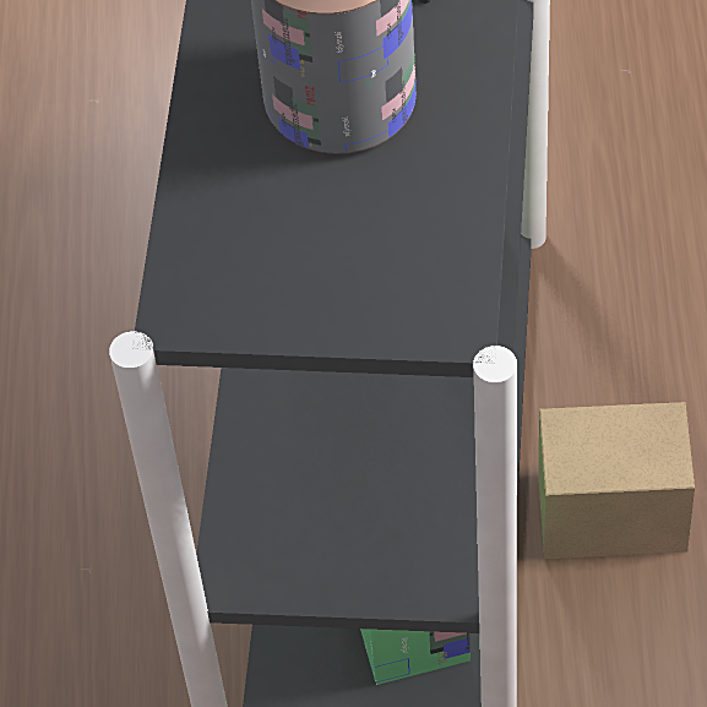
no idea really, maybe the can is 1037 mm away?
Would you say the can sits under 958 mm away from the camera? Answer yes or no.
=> no
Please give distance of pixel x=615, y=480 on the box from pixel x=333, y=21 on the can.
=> 559 mm or so.
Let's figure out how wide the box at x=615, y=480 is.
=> I'd estimate 97 mm.
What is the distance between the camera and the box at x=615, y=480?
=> That's 1657 mm.
